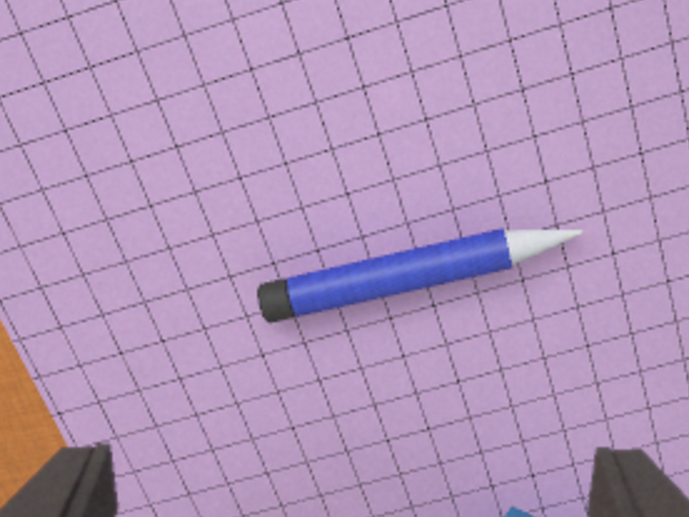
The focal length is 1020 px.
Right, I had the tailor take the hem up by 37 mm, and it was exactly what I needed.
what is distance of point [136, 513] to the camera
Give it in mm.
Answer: 359 mm
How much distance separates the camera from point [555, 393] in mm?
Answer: 336 mm
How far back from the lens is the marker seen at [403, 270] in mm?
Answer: 308 mm
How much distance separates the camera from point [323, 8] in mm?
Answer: 292 mm
